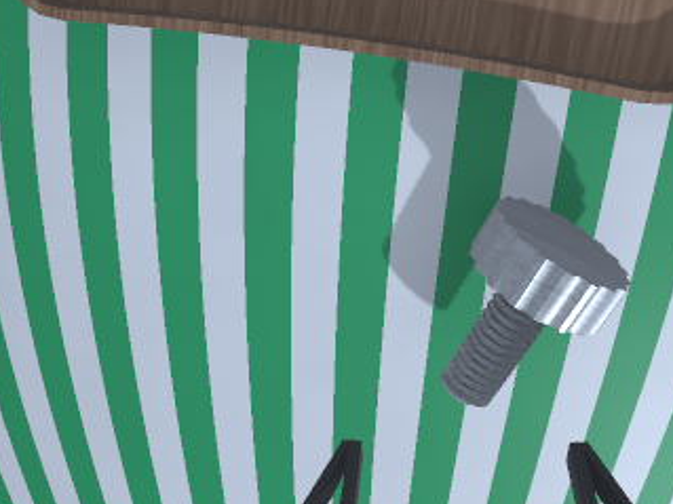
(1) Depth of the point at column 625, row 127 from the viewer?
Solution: 0.191 m
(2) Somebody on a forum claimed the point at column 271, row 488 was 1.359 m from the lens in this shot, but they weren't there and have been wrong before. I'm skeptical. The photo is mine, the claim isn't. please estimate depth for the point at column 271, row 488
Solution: 0.286 m
